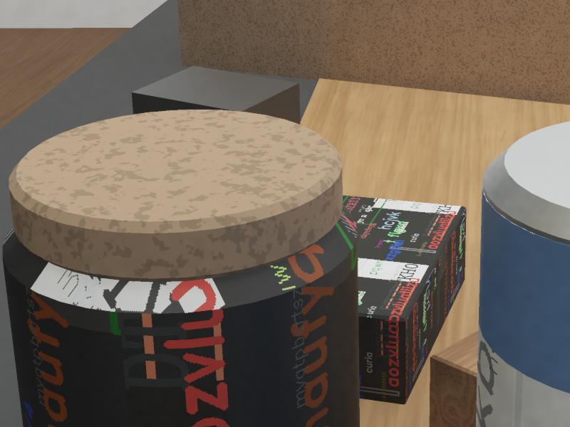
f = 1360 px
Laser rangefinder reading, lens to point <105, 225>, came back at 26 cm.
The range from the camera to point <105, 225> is 26 cm.
